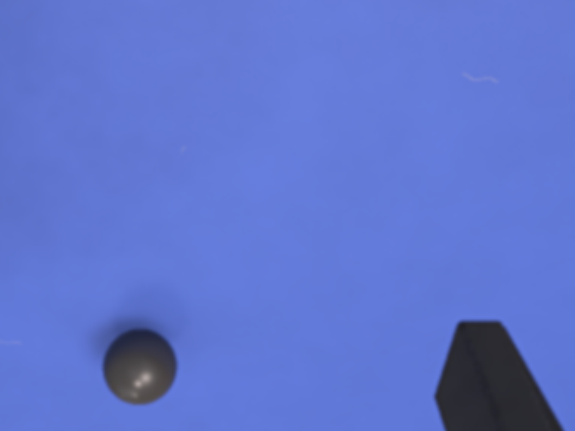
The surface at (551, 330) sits 419 millimeters from the camera.
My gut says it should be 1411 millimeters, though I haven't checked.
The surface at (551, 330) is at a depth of 419 millimeters.
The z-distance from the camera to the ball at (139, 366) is 368 millimeters.
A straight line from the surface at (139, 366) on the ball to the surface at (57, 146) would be 120 millimeters long.
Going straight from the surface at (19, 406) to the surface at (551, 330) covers 308 millimeters.
